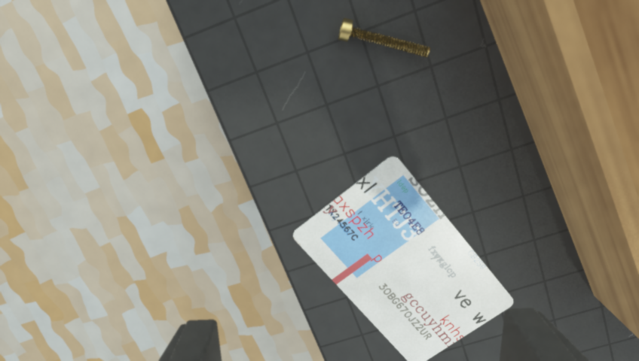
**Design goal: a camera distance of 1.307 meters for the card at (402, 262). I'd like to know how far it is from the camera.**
roughly 0.184 meters

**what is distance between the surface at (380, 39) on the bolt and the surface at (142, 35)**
roughly 1.006 meters

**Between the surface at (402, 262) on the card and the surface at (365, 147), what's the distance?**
roughly 0.052 meters

